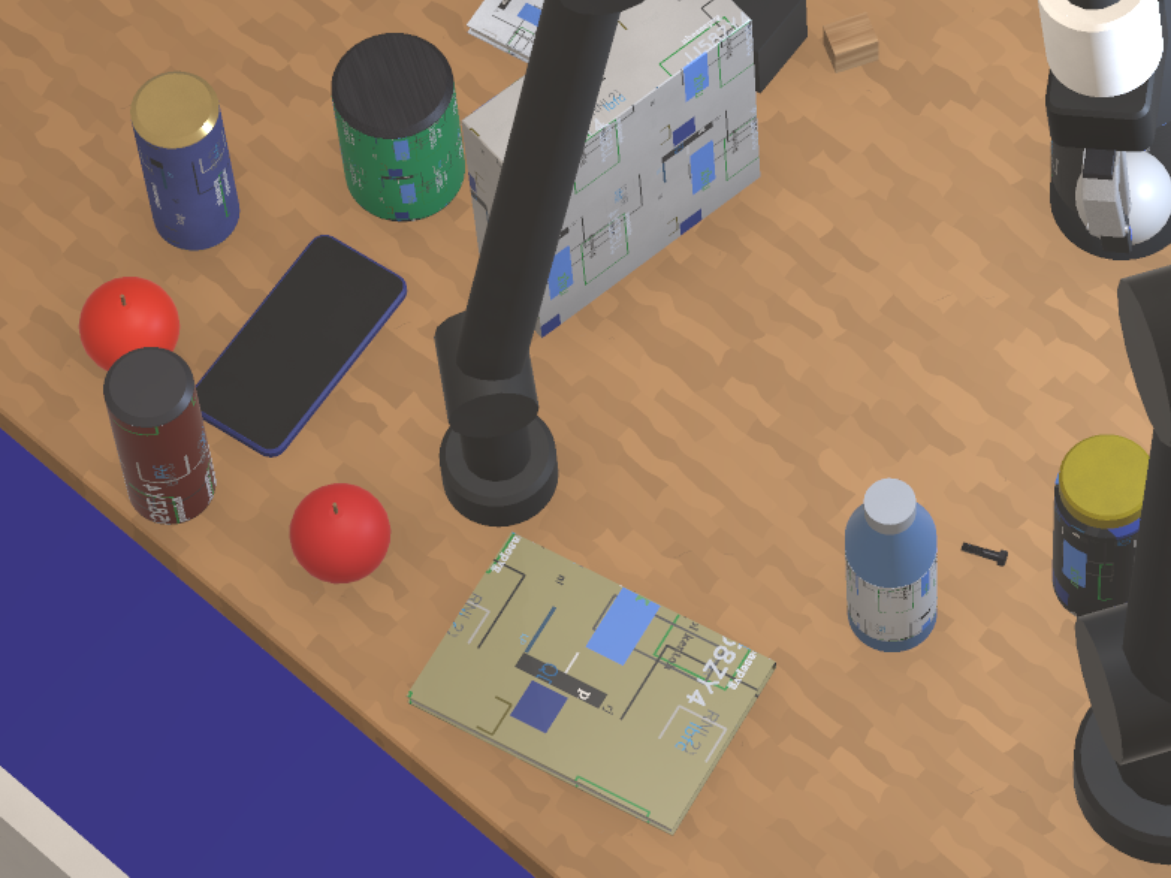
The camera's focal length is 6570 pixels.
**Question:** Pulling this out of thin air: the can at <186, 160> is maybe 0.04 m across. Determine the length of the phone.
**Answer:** About 0.14 m

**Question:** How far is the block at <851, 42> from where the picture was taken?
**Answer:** About 4.06 m

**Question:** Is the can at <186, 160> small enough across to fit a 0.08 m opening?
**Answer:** Yep

